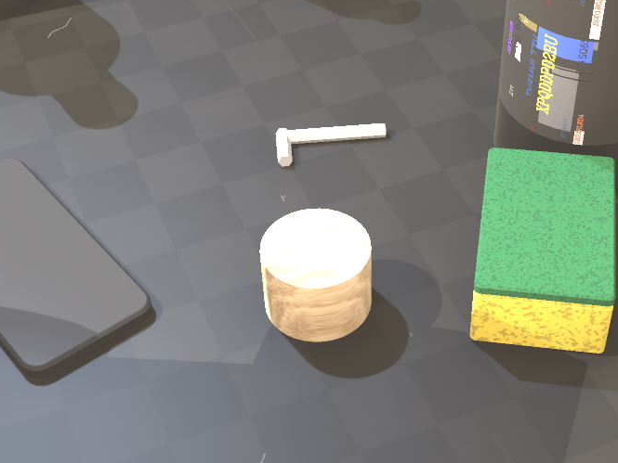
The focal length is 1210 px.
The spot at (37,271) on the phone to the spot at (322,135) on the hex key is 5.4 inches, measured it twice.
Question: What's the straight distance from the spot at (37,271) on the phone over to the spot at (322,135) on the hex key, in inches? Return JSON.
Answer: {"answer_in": 5.4}

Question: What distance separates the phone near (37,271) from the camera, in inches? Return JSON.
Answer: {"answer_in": 18.7}

